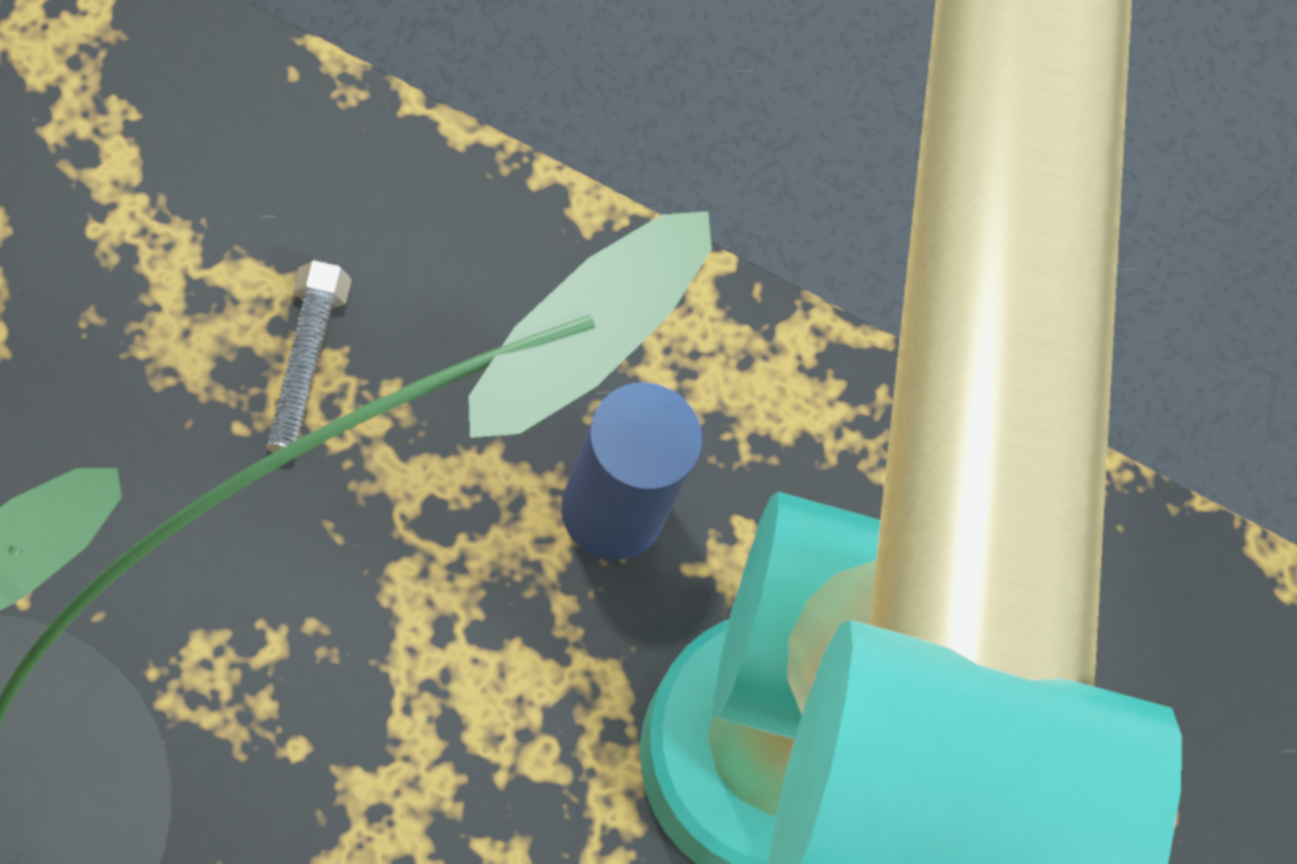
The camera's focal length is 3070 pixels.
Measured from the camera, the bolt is 121 centimetres away.
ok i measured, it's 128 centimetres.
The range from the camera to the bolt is 128 centimetres.
